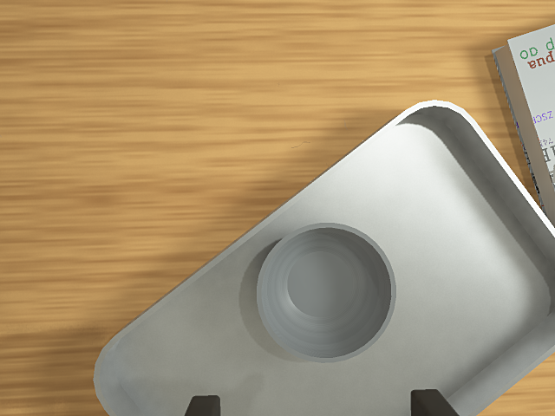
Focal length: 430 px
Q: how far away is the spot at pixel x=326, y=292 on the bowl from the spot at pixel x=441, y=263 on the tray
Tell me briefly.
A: I'd say 8.2 centimetres.
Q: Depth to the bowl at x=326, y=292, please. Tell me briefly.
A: Approximately 28.1 centimetres.
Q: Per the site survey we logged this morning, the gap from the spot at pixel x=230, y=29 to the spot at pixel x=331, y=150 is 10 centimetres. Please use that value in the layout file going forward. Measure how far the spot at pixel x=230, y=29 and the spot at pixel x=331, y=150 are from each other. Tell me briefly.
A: It comes to 10 centimetres.
